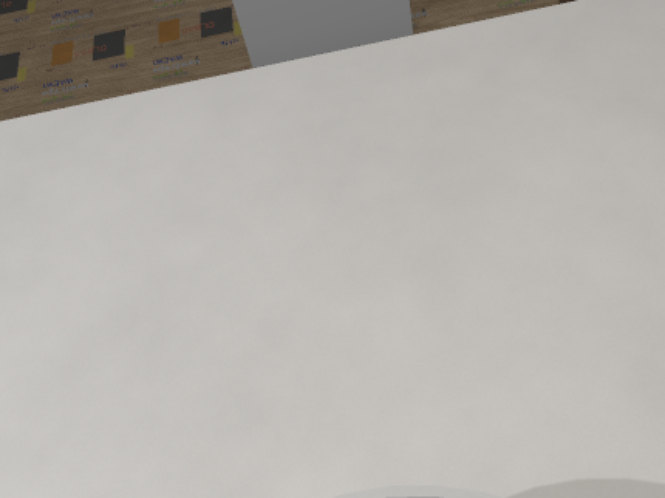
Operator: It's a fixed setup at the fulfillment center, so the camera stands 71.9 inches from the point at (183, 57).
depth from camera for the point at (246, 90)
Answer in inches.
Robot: 15.5 inches from the camera.
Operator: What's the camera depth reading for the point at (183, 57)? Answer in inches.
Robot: The camera is 71.9 inches from the point at (183, 57).
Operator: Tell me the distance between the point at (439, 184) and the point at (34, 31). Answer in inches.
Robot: 72 inches
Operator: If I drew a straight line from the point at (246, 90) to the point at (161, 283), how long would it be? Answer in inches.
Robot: I get 4.2 inches.
